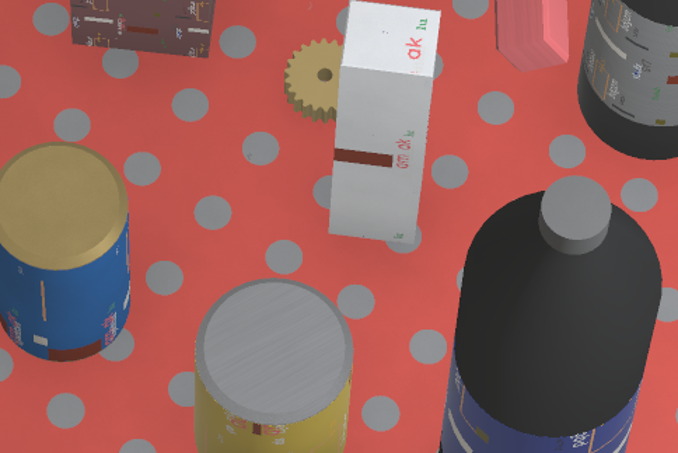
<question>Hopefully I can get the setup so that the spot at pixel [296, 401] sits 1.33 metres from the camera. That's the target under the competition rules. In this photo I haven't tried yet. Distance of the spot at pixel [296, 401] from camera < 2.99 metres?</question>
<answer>Yep.</answer>
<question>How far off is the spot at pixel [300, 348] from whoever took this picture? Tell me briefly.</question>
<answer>The camera is 2.21 metres from the spot at pixel [300, 348].</answer>
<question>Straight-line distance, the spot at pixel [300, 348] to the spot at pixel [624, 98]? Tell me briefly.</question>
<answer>Looks like 0.23 metres.</answer>
